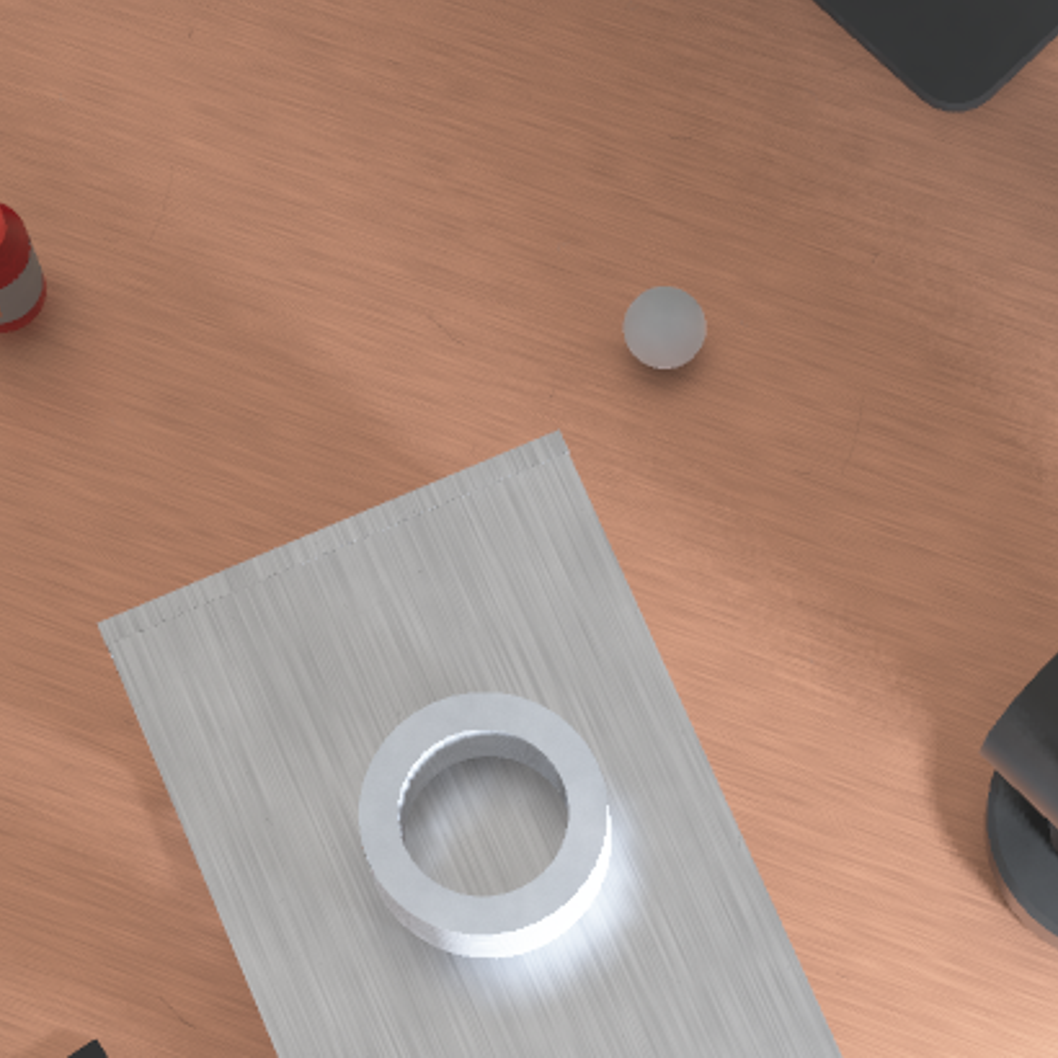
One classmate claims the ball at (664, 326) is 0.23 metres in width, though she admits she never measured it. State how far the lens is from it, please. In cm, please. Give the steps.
True size ≈ 4.1 cm
Edges: (625, 327), (705, 327)
Size in pixels = 705 - 625 = 80 px
Focal length ≈ 5130 px
Distance = focal length · true size / size in pixels = 5130 · 4.1 / 80 = 262.9 cm
